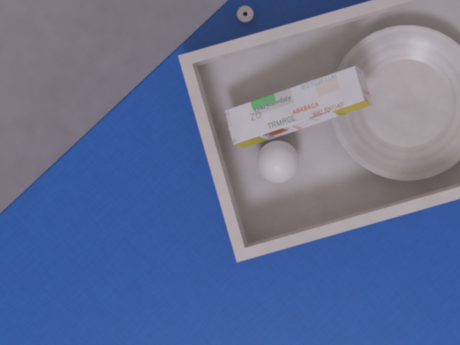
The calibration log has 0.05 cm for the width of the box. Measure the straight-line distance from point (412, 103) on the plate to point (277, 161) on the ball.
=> 0.19 meters
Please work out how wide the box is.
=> Roughly 0.05 meters. The 0.05 cm figure must have the wrong number or unit.
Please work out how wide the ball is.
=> 0.05 meters
